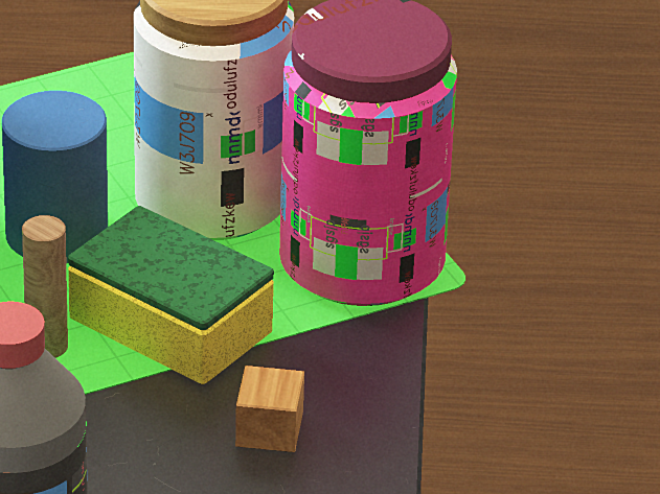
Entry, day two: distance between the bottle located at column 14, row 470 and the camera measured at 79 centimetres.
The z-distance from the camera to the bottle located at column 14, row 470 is 79 centimetres.
